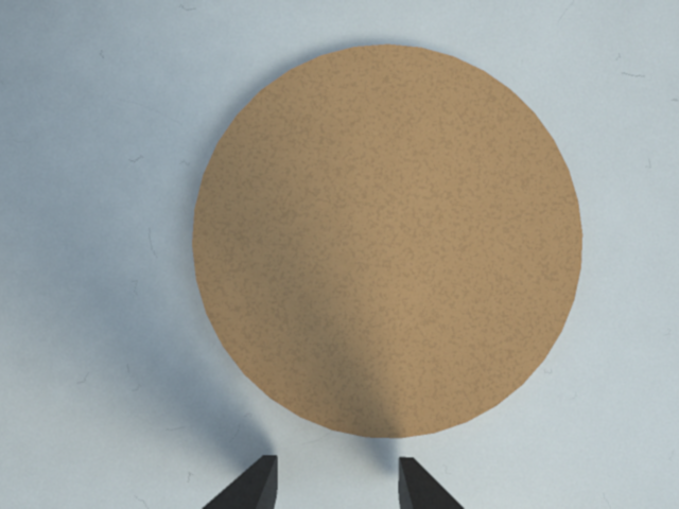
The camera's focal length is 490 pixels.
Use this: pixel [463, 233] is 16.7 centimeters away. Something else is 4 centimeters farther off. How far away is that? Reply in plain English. It works out to 20.7 centimeters.
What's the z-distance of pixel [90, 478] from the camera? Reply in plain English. 16.2 centimeters.
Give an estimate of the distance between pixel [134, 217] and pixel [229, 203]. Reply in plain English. It comes to 3.3 centimeters.
